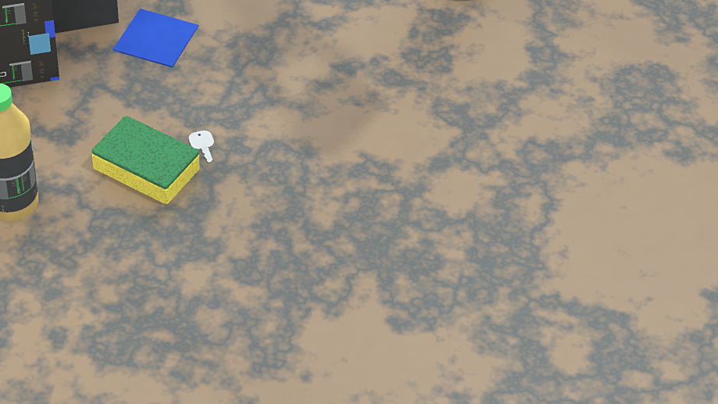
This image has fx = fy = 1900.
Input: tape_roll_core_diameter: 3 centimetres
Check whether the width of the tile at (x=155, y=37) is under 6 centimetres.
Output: no
